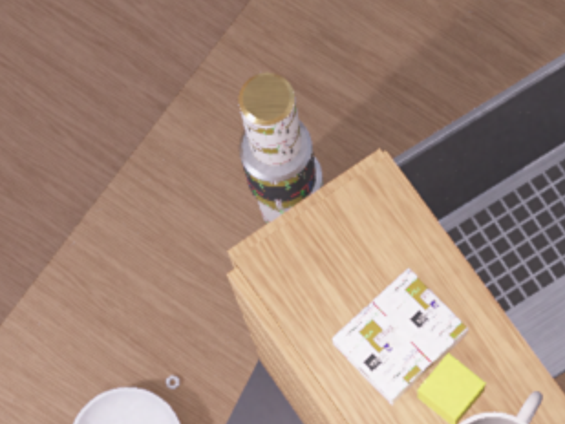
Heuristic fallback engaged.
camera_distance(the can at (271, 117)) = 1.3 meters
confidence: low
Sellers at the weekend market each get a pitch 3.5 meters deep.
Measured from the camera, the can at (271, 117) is 1.8 meters away.
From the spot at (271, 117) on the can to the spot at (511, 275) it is 0.4 meters.
